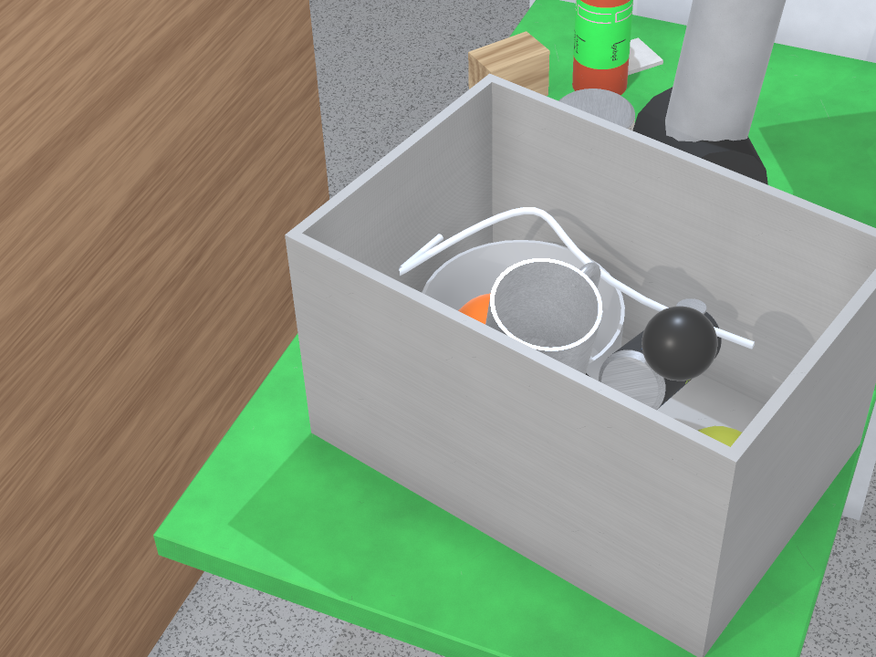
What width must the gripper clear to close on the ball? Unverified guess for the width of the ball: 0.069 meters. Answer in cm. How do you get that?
Distance ≈ 103.0 cm
Edge pixels: (641, 343), (716, 343)
Span in the image = 716 - 641 = 75 px
Focal length ≈ 1450 px
Actual span = distance · span in the image / focal length = 103.0 · 75 / 1450 = 5.3 cm
